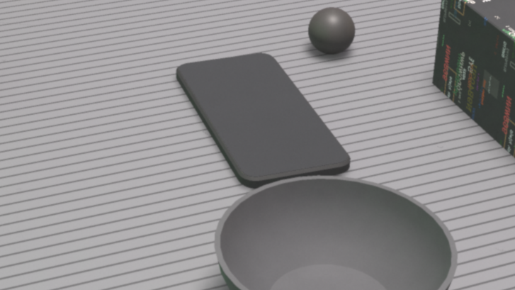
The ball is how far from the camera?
90.1cm or so.
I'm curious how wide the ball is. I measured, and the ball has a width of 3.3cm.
3.3cm
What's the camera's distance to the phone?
Depth: 82cm.
